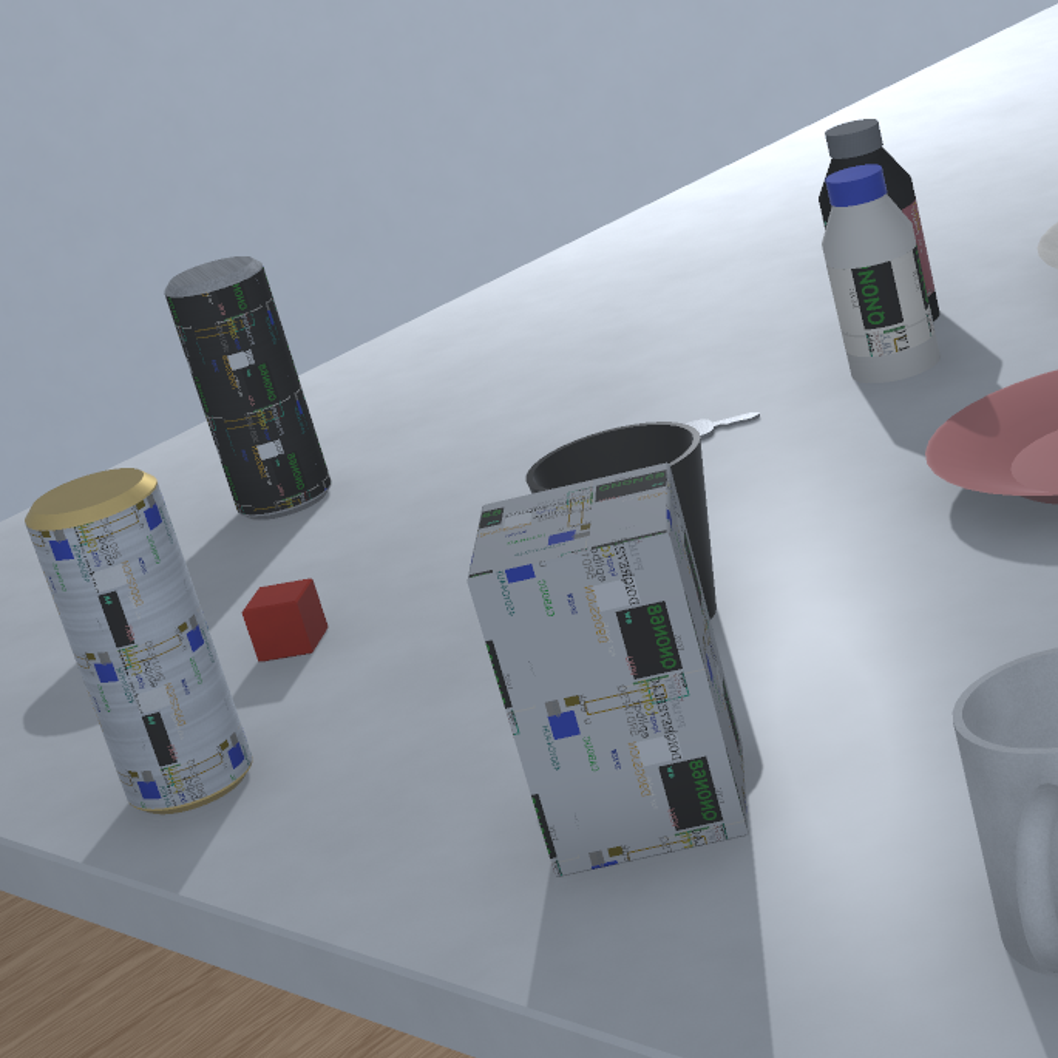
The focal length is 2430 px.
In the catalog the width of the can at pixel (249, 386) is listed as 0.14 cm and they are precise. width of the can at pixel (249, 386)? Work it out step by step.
0.14 cm can't be right, so I'll go by the picture.
Distance ≈ 128.4 cm
Opposite edges: (201, 404), (295, 373)
Span in the image = sqrt((295 - 201)^2 + (404 - 373)^2) = 99 px
Physical span = distance * span in the image / focal length = 128.4 * 99 / 2430 = 5.2 cm
